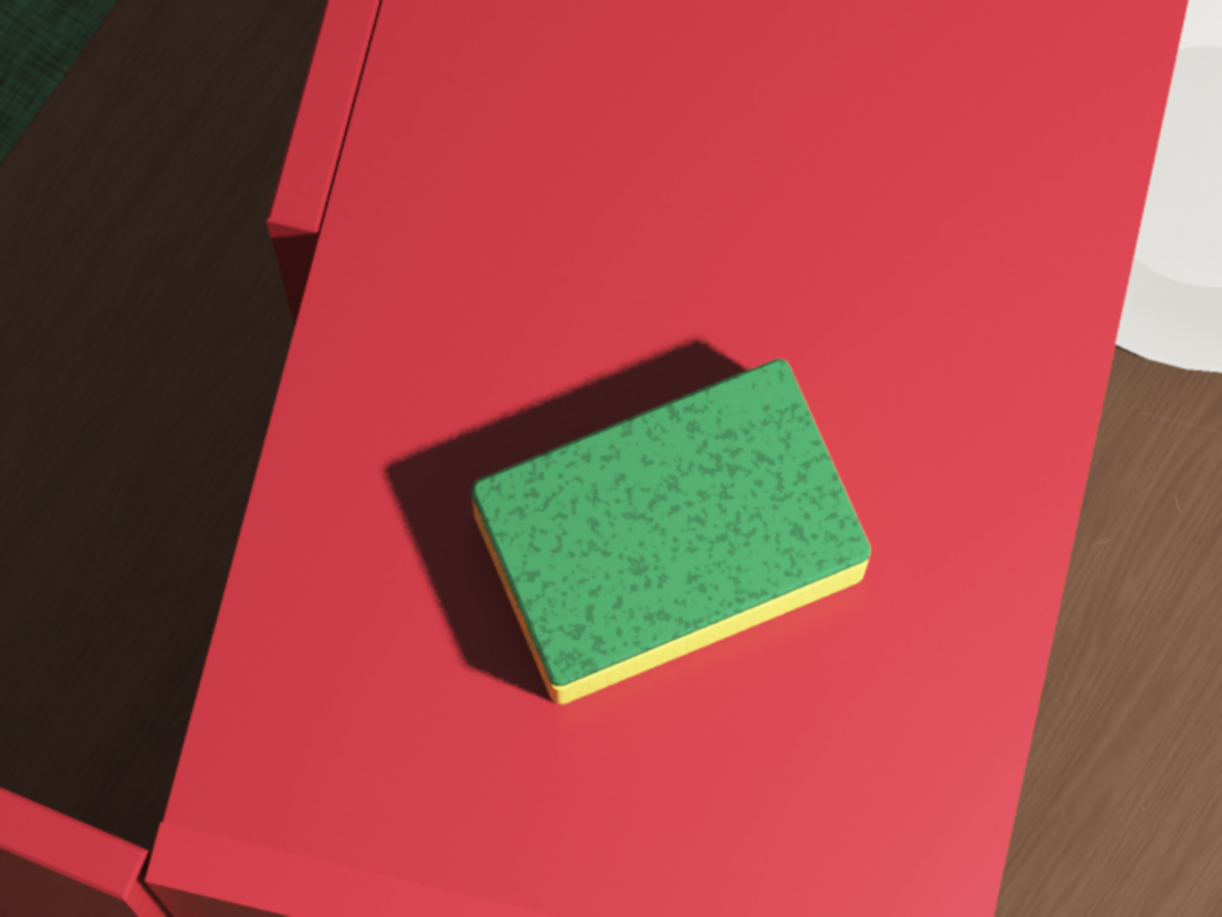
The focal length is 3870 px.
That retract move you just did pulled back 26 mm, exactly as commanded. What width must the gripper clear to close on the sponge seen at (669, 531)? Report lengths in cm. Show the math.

Depth ≈ 98.1 cm
Opposite edges: (626, 420), (716, 639)
Size in pixels = √((716 - 626)² + (639 - 420)²) = 237 px
Physical size = depth × size in pixels / focal length = 98.1 × 237 / 3870 = 6.0 cm
